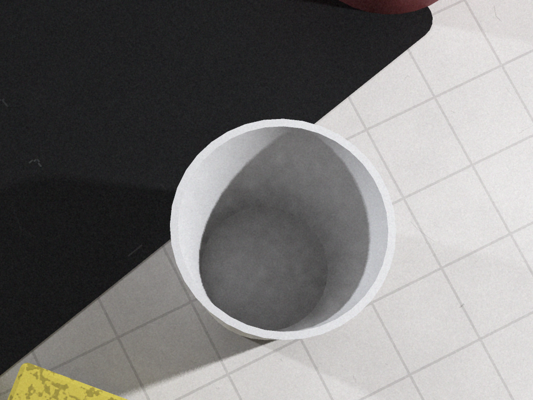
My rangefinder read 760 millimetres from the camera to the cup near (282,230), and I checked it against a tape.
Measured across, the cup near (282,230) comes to 101 millimetres.
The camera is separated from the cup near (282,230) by 760 millimetres.
